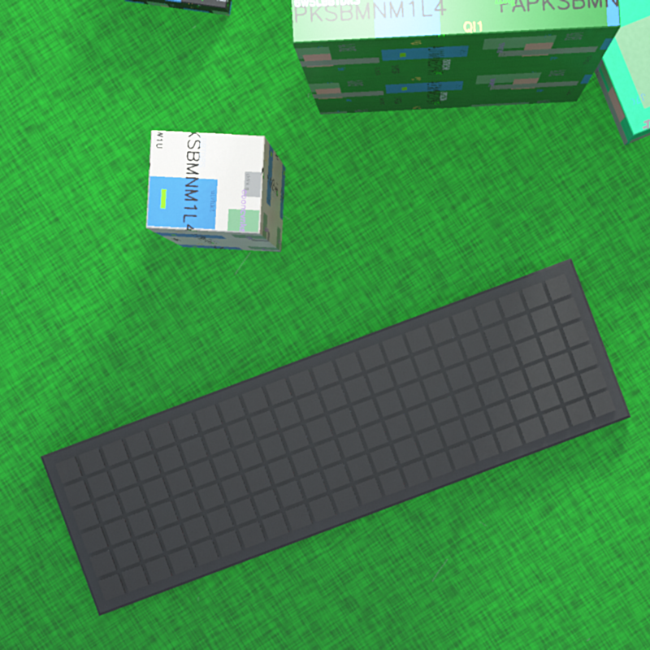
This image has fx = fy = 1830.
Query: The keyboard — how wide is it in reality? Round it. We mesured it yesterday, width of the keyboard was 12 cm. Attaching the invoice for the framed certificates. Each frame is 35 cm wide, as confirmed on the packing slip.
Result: 12 cm
